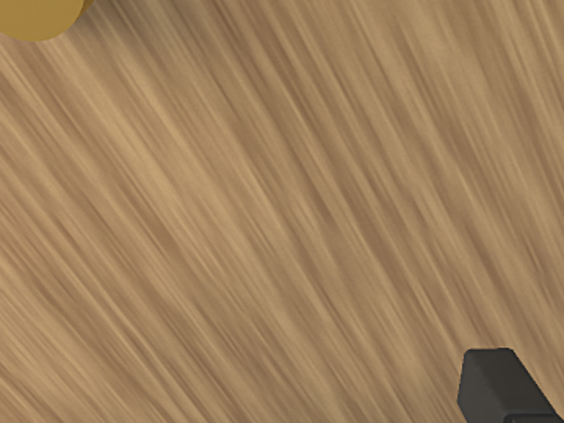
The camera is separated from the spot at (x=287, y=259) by 23.4 centimeters.
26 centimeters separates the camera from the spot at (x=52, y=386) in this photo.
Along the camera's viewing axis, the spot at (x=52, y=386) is 26 centimeters out.
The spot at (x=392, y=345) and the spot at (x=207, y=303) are 7 centimeters apart.
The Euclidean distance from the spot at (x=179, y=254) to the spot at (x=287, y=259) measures 3.7 centimeters.
